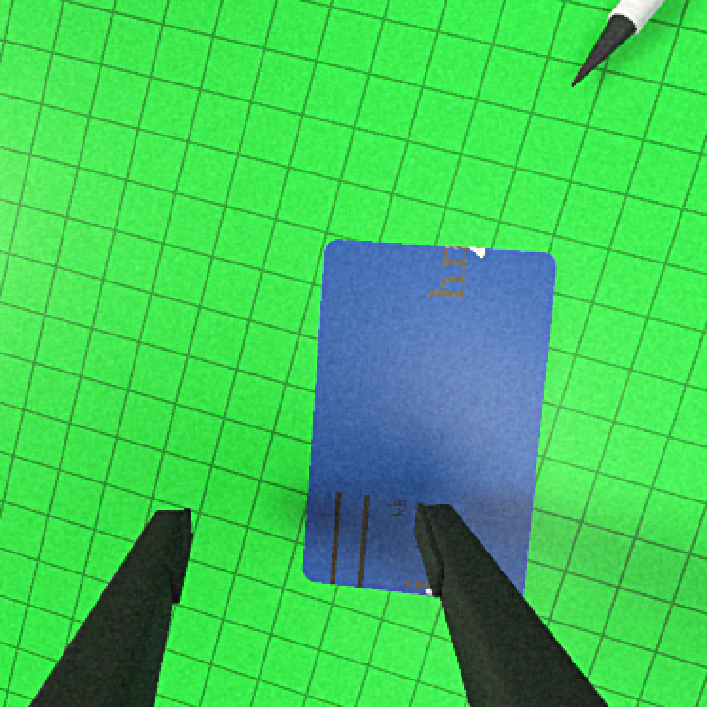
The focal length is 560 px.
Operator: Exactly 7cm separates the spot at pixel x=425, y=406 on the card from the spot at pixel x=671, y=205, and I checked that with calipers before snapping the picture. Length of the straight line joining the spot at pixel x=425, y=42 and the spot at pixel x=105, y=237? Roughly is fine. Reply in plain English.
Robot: The vector from the spot at pixel x=425, y=42 to the spot at pixel x=105, y=237 has a length of 9cm.
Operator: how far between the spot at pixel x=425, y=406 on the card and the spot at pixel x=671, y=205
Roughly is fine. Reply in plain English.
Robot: As the crow flies, the spot at pixel x=425, y=406 on the card to the spot at pixel x=671, y=205 is 7cm.
